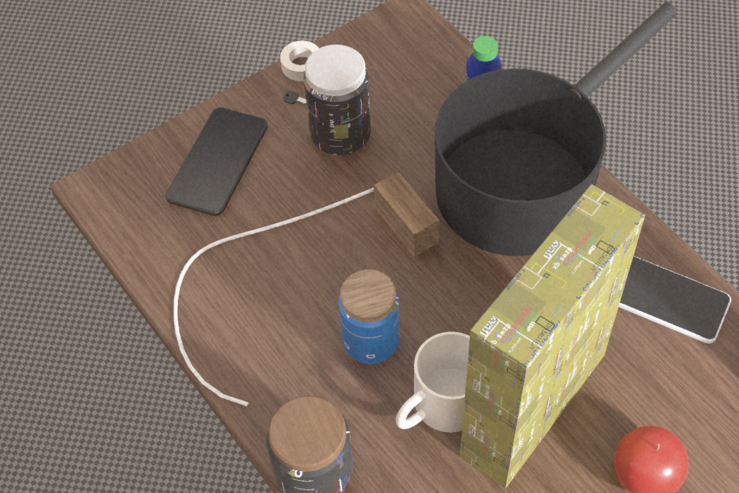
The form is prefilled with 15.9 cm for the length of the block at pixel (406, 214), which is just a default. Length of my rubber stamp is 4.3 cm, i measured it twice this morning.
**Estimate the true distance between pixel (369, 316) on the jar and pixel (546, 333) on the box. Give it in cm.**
26.6 cm

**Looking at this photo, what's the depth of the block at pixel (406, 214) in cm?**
136.2 cm

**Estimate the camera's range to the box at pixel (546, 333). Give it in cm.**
101 cm

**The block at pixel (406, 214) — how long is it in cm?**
9.8 cm

